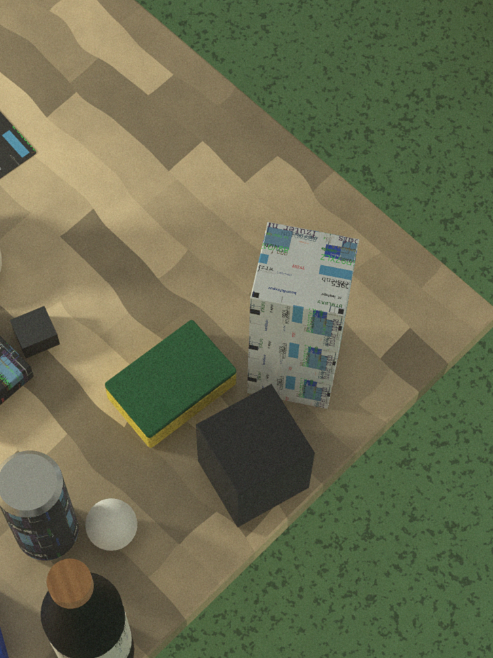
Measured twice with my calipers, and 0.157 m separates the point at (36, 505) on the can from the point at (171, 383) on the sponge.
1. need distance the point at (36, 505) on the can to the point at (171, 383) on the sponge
0.157 m
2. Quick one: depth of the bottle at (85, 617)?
0.804 m.
